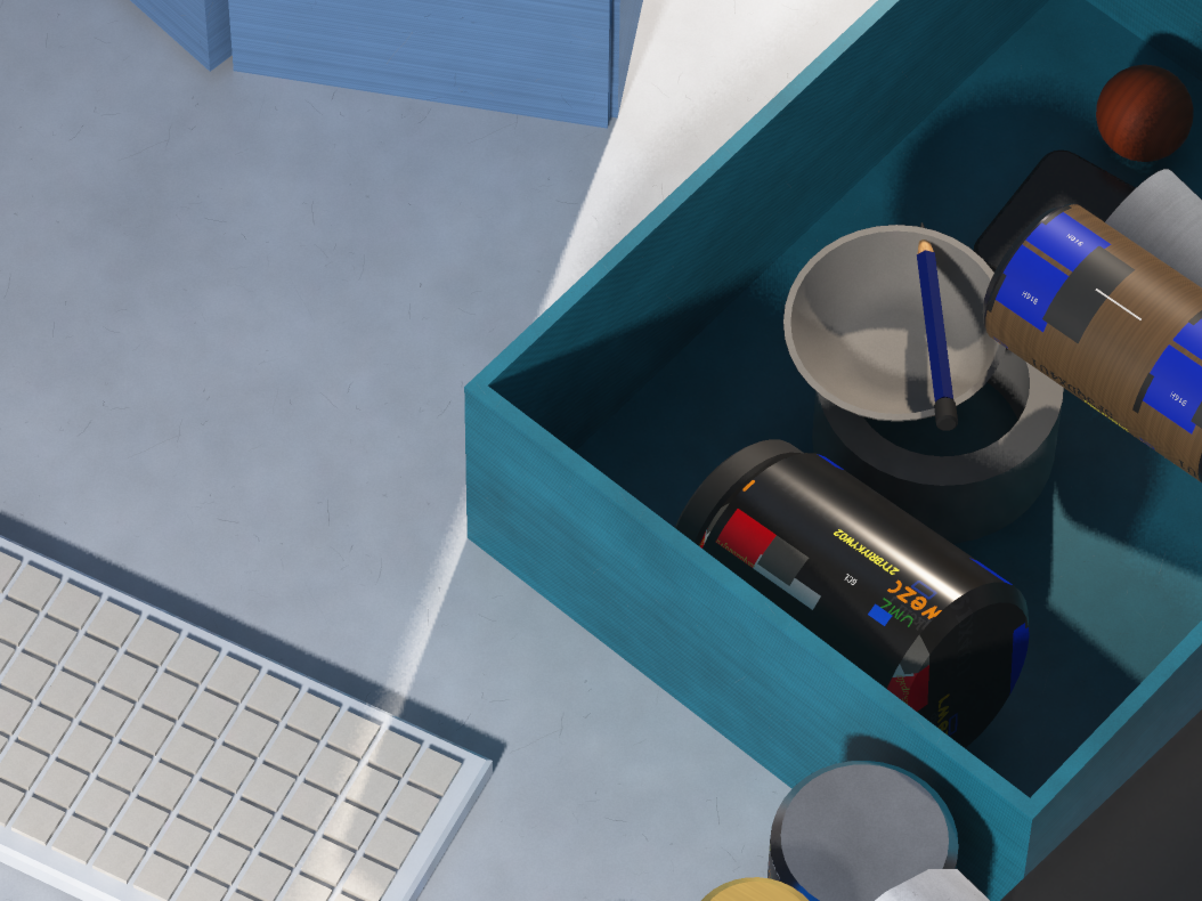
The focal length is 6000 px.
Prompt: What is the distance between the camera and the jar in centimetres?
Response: 242 centimetres

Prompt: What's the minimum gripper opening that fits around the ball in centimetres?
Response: 4 centimetres

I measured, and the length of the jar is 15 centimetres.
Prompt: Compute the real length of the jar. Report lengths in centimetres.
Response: 15 centimetres

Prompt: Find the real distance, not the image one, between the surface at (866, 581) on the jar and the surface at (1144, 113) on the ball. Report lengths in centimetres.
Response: 31 centimetres

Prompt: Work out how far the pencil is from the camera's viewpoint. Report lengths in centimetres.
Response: 247 centimetres

